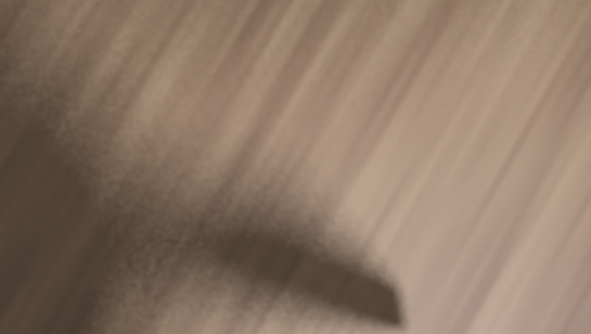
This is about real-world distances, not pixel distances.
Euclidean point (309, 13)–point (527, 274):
8.7 cm
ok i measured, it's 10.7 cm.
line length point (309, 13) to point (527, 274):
10.7 cm
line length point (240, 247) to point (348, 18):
7.8 cm
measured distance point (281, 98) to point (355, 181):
3.5 cm
